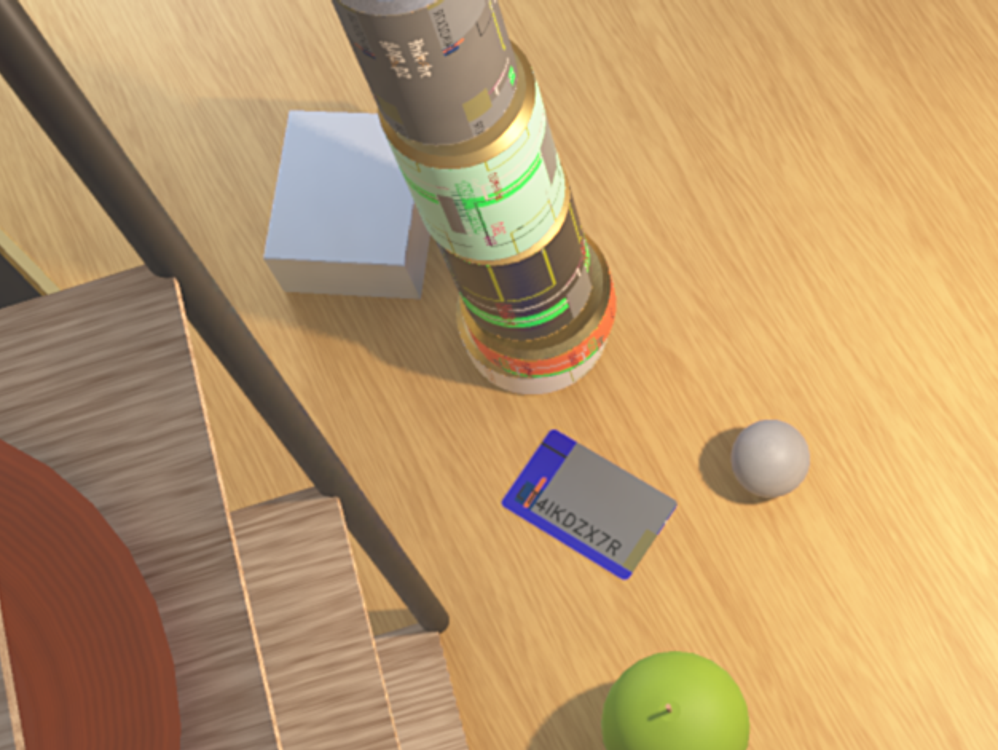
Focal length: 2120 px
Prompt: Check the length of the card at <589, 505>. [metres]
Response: around 0.085 m

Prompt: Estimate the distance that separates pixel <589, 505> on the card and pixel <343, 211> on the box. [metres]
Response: around 0.221 m

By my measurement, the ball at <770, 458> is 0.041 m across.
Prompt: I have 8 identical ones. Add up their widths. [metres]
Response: 0.328 m

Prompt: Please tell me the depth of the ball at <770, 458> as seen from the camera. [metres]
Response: around 1.139 m

